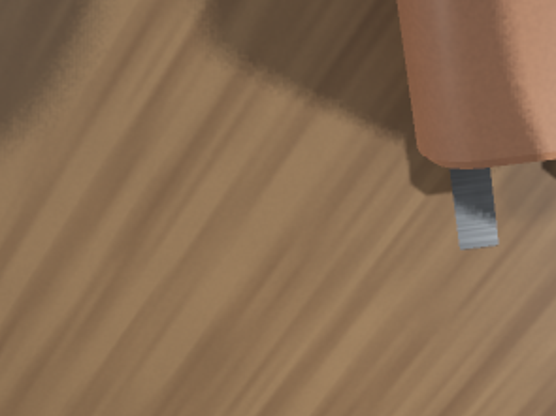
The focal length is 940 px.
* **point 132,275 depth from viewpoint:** 17 centimetres
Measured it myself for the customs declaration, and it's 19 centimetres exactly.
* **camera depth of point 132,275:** 19 centimetres
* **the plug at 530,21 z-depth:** 14 centimetres
